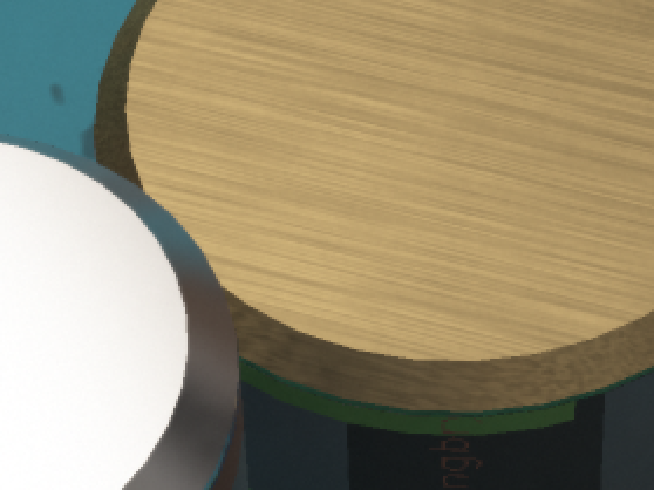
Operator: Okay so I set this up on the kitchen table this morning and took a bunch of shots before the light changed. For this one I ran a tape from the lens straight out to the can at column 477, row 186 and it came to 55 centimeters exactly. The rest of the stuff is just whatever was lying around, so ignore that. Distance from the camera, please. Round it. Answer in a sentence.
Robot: Measured from the camera, the can at column 477, row 186 is 55 centimeters away.
